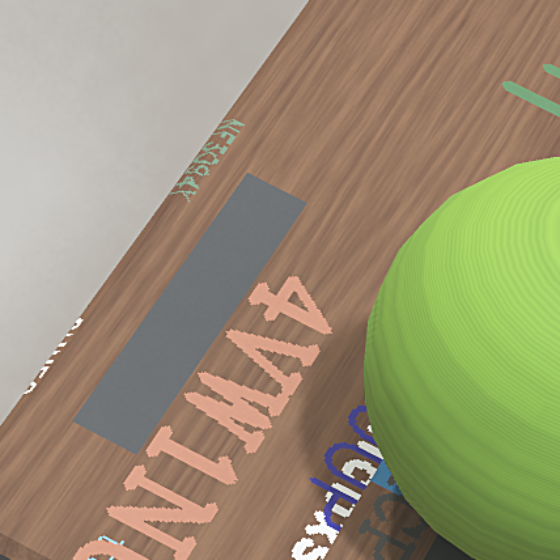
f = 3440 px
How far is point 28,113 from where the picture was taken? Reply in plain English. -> Roughly 155.4 cm from the viewpoint.
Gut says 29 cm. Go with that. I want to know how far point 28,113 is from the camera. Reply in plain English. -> Roughly 155.4 cm from the viewpoint.
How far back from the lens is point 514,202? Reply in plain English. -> The camera is 50.7 cm from point 514,202.
